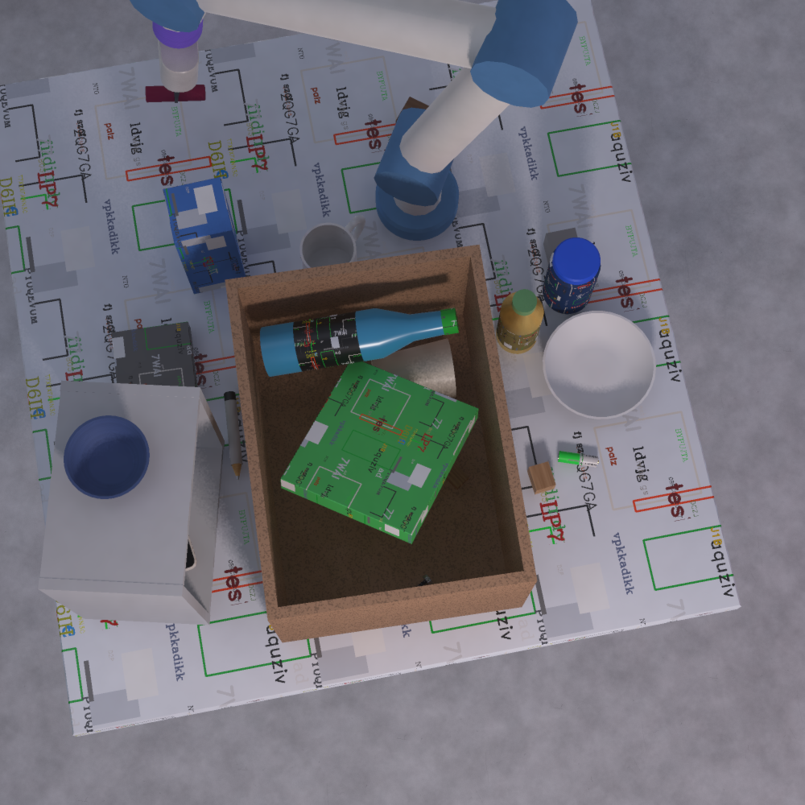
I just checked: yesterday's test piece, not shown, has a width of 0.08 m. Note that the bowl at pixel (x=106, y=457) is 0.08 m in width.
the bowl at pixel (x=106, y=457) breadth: 0.08 m.
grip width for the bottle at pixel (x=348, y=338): 0.05 m.
